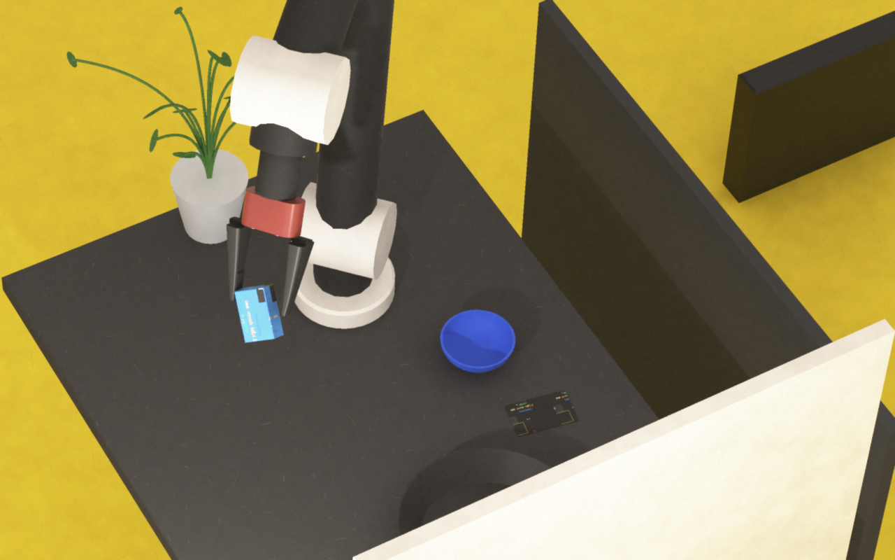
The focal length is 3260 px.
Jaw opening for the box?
Just about 0.05 m.
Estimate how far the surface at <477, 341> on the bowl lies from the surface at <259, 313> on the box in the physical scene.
Somewhere around 0.52 m.
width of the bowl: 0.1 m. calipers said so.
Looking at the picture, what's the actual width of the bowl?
The stated value is 0.1 m.
